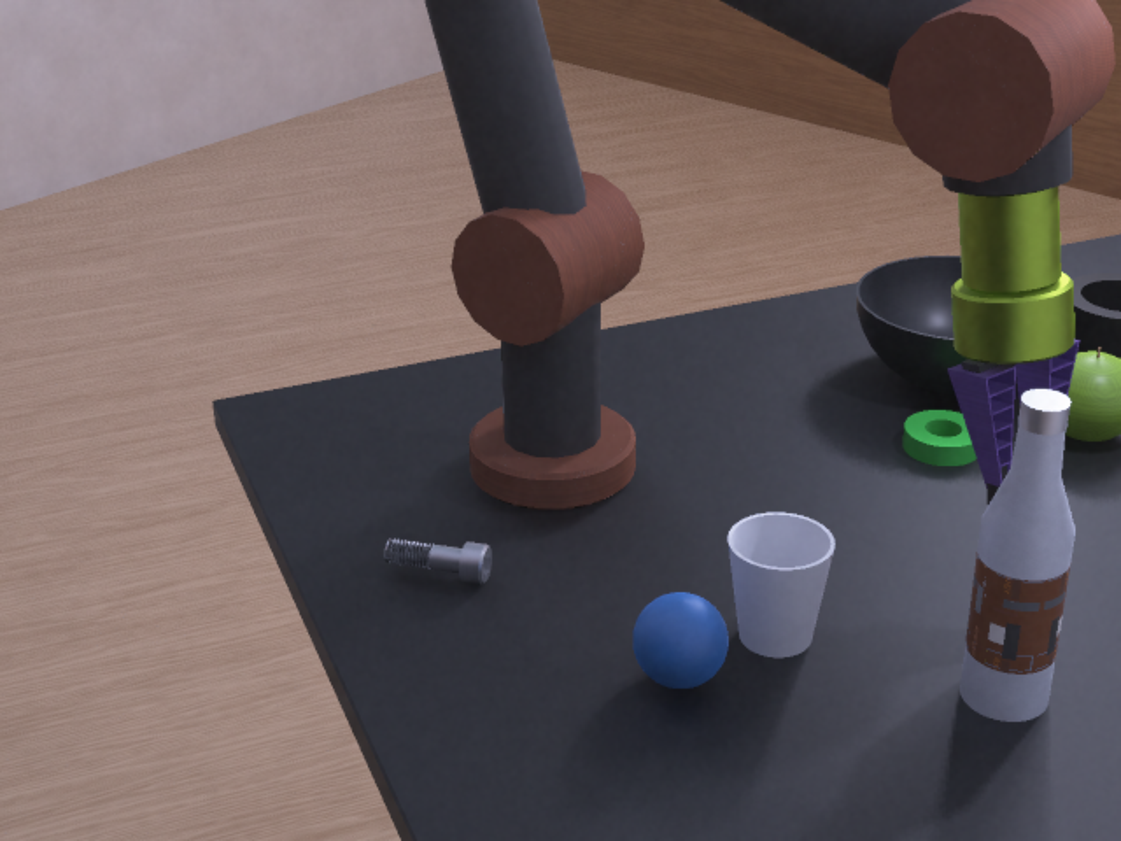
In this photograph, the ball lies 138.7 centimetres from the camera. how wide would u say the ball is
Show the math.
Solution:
Distance = 138.7 cm, as given
Edge pixels: (633, 640), (727, 640)
Size in the image = 727 - 633 = 94 px
Focal length ≈ 1670 px
Physical size = distance × size in the image / focal length = 138.7 × 94 / 1670 = 7.8 cm
